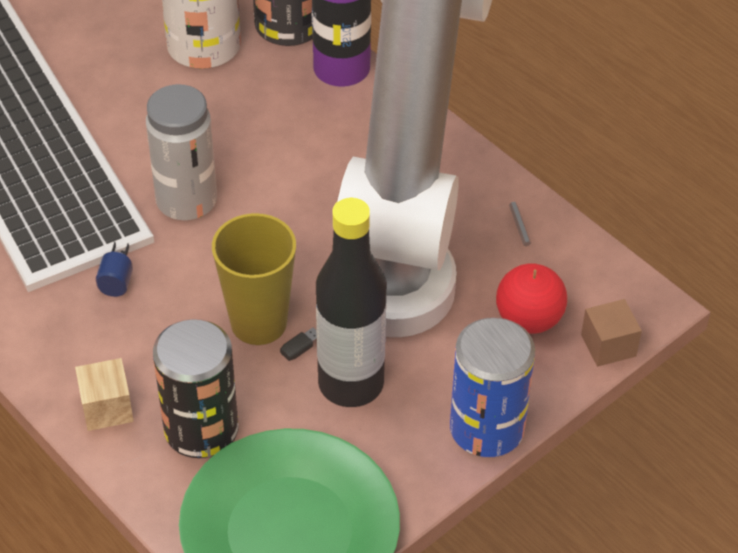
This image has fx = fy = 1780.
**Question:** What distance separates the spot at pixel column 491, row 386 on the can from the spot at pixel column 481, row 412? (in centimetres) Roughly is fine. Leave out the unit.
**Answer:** 4

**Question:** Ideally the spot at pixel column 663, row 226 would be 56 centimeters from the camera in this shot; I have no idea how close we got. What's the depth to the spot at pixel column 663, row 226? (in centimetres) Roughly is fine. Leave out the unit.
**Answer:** 271

